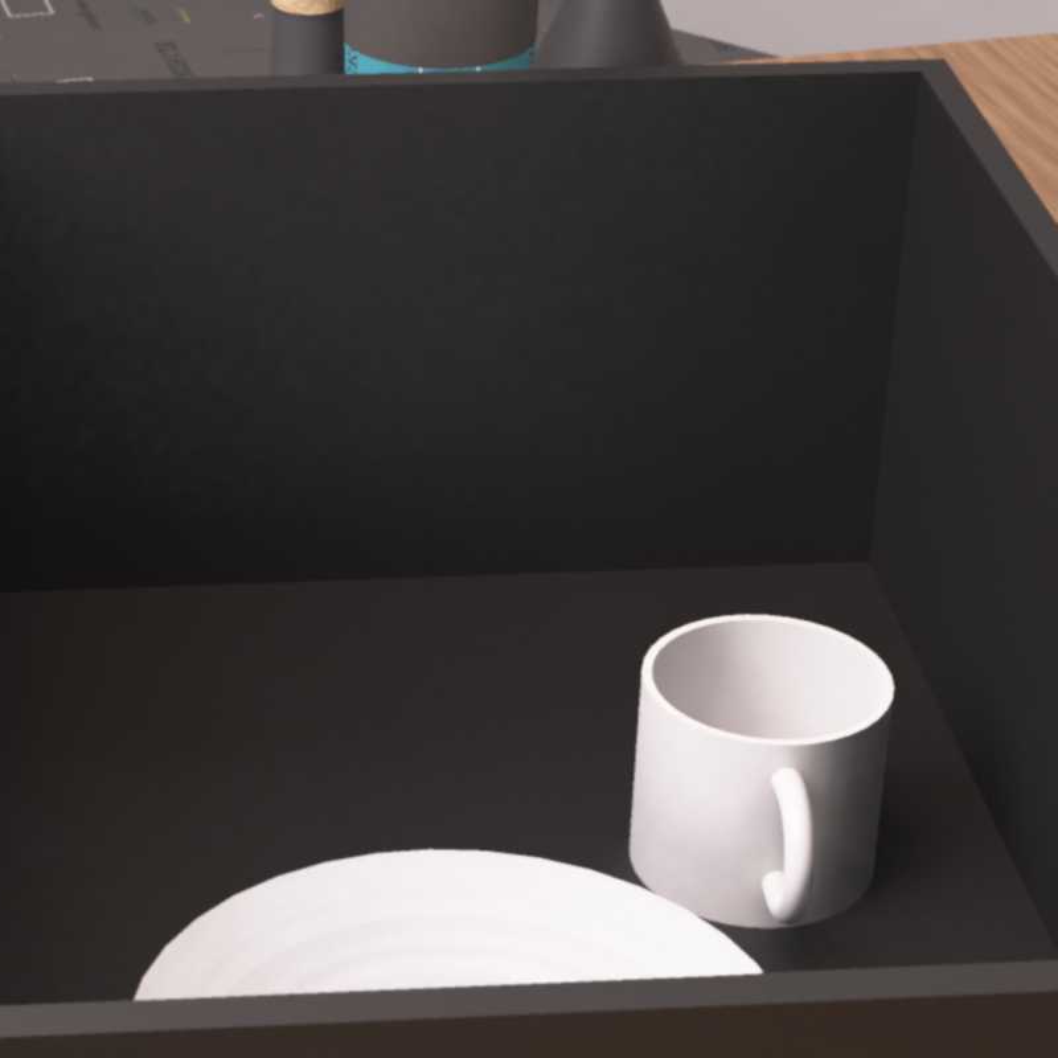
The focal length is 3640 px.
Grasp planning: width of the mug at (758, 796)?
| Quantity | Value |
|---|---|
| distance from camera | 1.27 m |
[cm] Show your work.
Depth ≈ 127.0 cm (your figure)
Edge pixels: (636, 757), (881, 785)
Size in pixels = √((881 - 636)² + (785 - 757)²) = 247 px
Physical size = depth × size in pixels / focal length = 127.0 × 247 / 3640 = 8.6 cm
